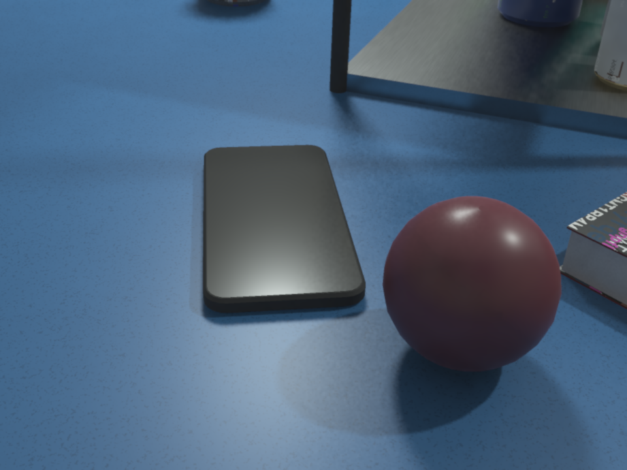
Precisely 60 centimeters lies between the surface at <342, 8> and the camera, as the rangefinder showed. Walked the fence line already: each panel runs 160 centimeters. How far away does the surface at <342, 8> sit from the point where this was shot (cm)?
60 centimeters
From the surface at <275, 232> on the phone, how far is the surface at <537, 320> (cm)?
17 centimeters
